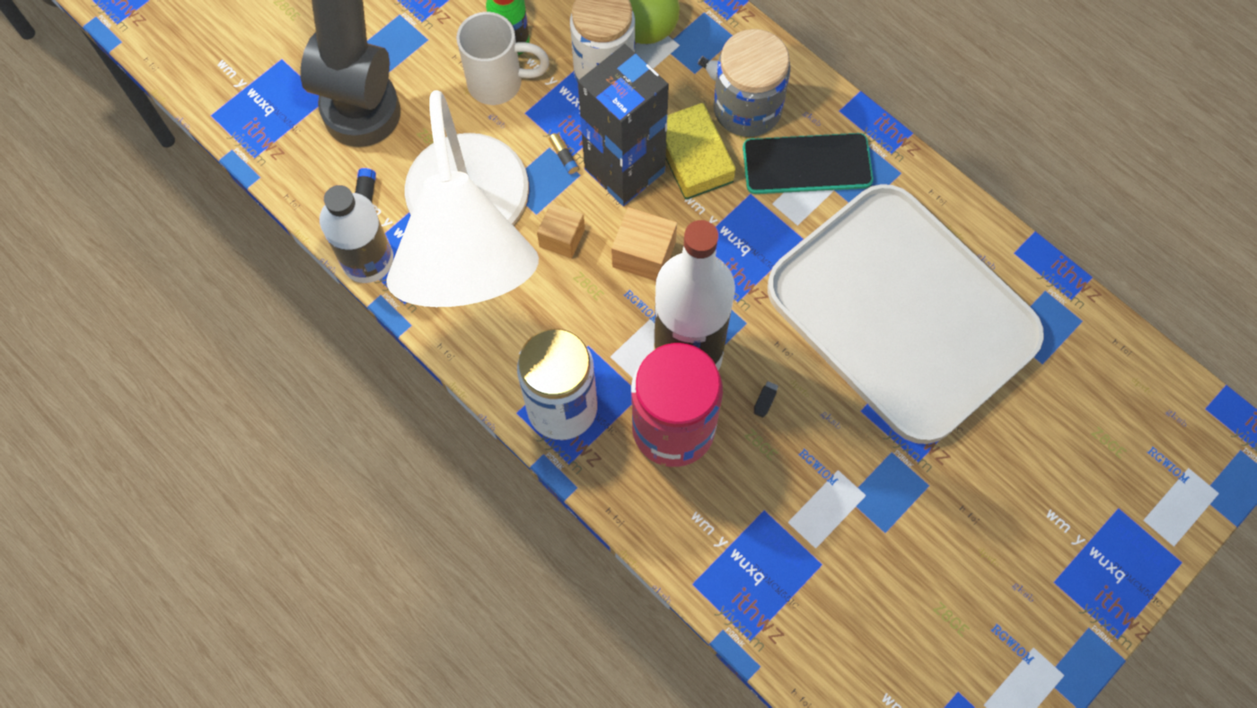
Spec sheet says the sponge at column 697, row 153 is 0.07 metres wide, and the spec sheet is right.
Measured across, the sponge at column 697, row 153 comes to 0.07 metres.
